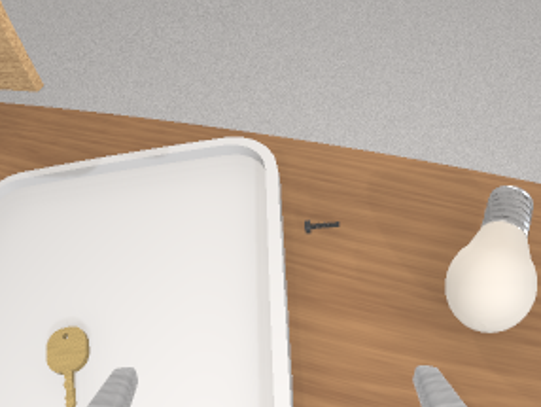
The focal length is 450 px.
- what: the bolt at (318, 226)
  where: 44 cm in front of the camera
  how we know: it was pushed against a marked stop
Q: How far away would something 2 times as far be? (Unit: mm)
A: 880 mm
